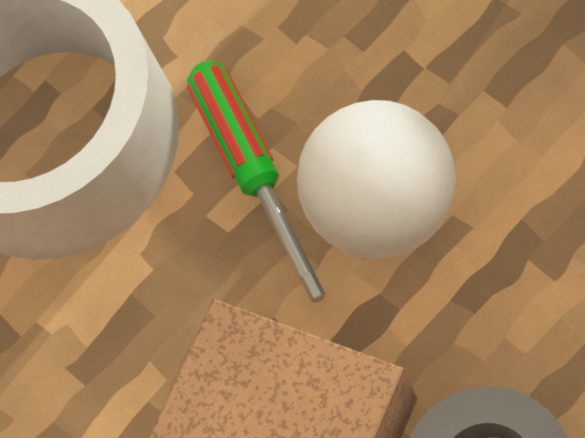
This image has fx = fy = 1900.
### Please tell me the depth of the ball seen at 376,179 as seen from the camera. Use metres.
Approx. 0.653 meters

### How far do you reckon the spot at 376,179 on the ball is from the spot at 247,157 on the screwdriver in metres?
Approx. 0.072 meters

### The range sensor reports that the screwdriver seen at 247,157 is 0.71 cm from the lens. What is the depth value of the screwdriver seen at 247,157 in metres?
I think there's been a mix-up: it looks like 0.708 meters, not 0.71 cm.

